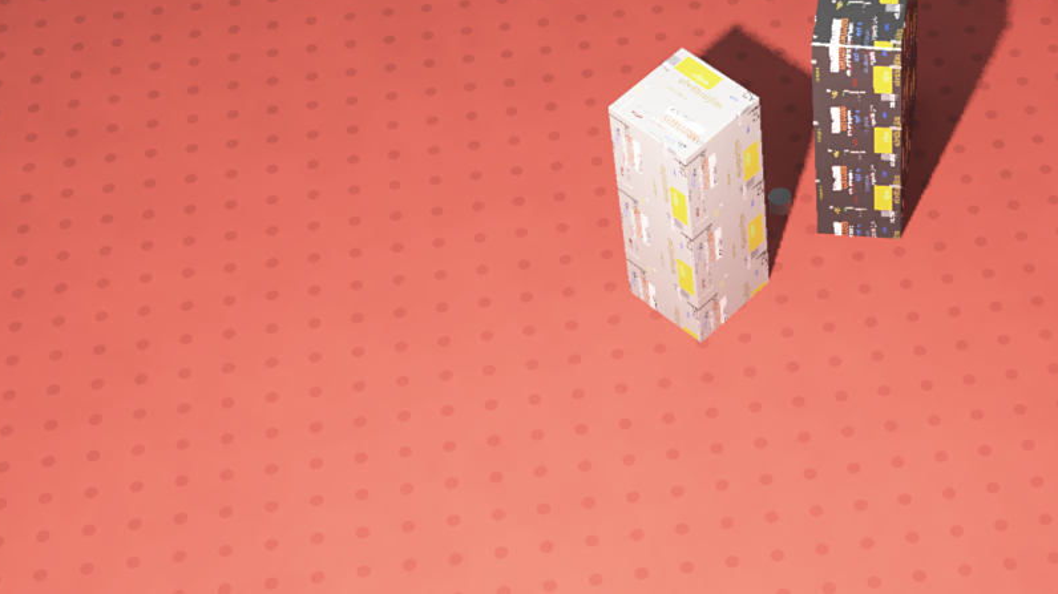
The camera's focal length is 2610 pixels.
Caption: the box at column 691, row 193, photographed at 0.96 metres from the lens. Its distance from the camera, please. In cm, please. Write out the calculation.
Distance ≈ 96.0 cm (your figure)
No estimate is needed, so the answer is 96.0 cm.
